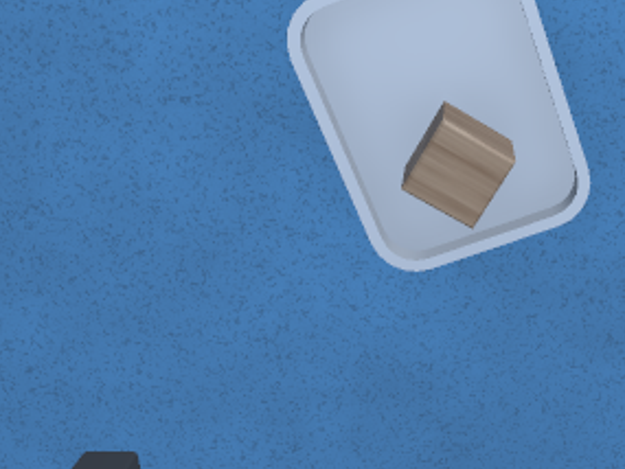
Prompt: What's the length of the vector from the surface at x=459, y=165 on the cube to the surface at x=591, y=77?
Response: approximately 5.3 cm

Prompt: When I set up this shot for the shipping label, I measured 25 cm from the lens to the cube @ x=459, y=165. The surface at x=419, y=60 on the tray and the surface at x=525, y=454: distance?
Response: approximately 14.6 cm

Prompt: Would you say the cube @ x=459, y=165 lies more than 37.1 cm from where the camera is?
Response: no

